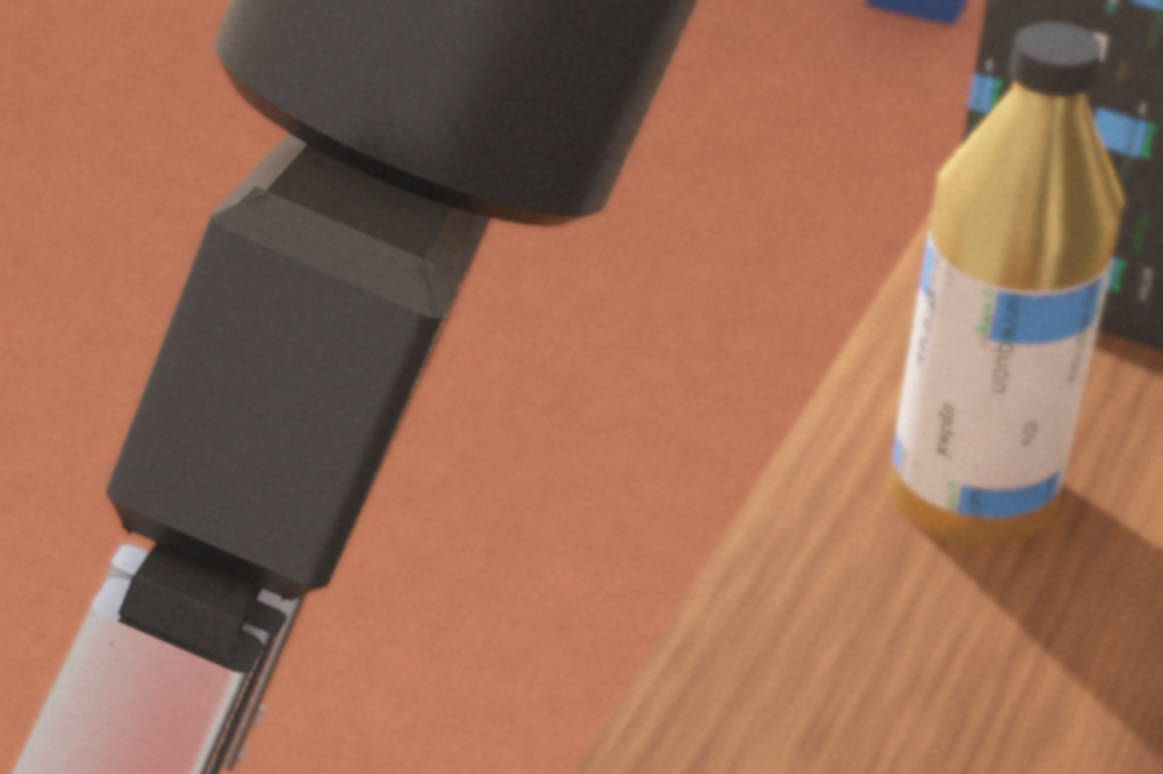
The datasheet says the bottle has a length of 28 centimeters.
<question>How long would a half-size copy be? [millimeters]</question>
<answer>That comes to 140 mm.</answer>
